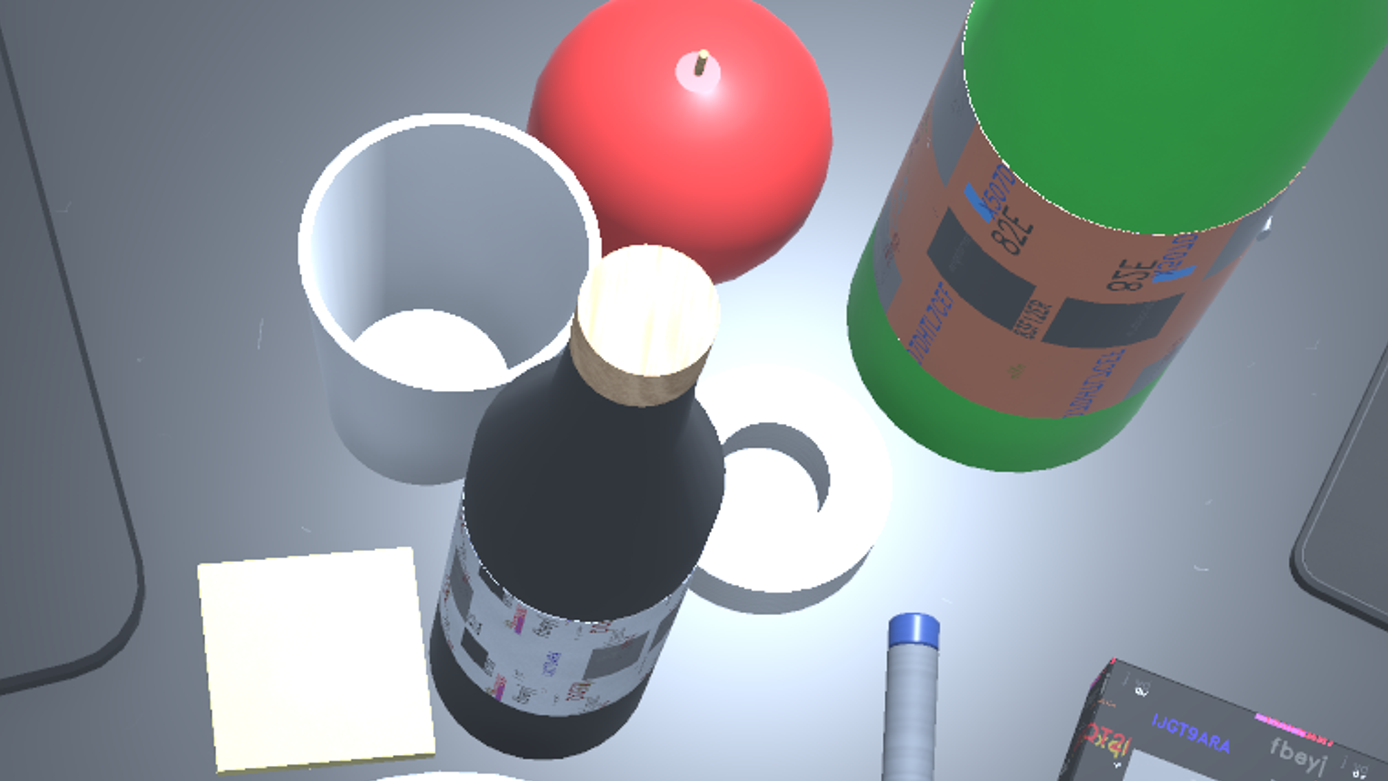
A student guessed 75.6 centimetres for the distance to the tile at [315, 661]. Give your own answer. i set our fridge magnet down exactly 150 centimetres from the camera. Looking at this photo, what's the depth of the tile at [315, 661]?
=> roughly 98.3 centimetres
